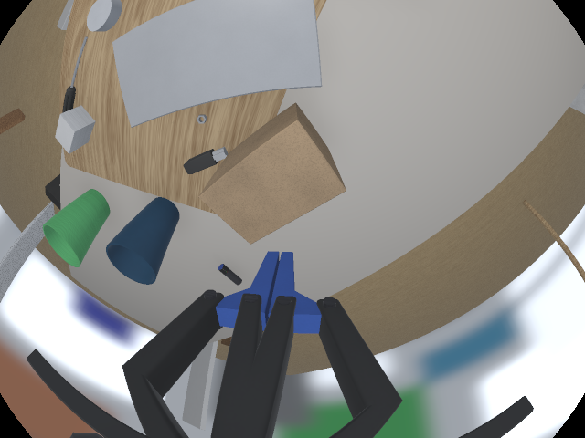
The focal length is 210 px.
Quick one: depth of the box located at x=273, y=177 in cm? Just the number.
14.1
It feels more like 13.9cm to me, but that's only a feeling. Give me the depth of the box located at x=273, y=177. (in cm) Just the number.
14.1
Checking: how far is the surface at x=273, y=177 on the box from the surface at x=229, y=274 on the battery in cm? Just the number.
25.9
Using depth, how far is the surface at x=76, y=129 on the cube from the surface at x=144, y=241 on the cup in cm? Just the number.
18.4
